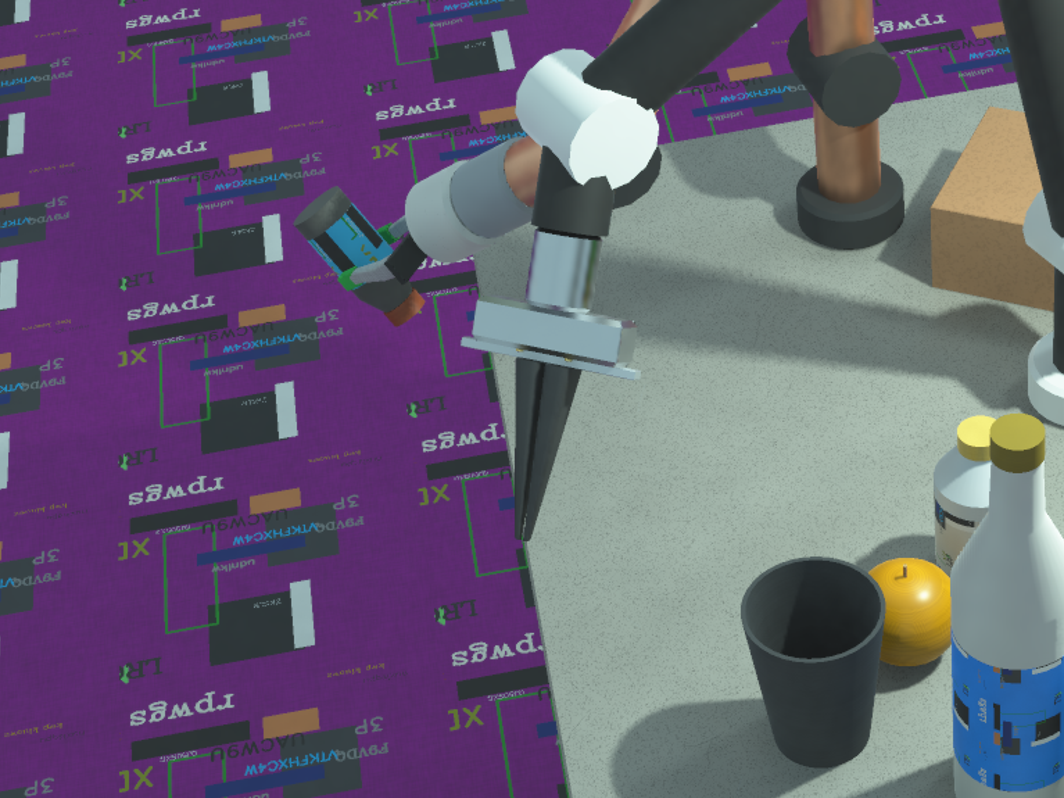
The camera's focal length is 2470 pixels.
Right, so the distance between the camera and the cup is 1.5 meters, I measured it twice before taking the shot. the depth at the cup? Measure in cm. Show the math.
Distance from the camera = 150.0 cm (from the question)
Answer: 150.0 cm
